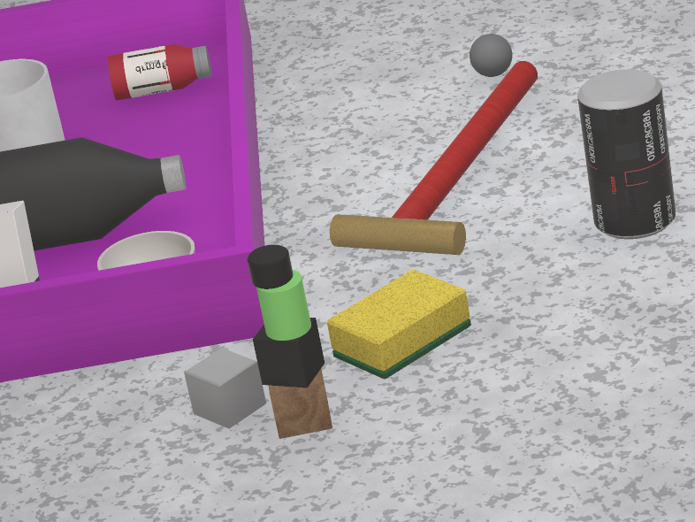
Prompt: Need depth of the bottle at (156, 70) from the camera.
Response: 2.26 meters

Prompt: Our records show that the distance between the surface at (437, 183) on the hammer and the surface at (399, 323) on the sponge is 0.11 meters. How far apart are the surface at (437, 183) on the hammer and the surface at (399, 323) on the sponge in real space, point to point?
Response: 0.11 meters

